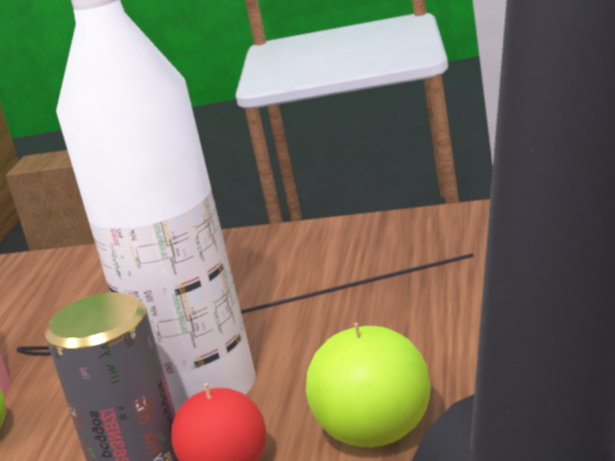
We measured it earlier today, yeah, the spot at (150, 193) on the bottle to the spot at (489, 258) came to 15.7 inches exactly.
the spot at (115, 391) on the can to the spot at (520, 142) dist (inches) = 16.3
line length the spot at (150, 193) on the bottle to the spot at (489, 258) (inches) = 15.7
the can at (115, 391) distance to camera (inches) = 27
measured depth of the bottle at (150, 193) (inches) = 28.5
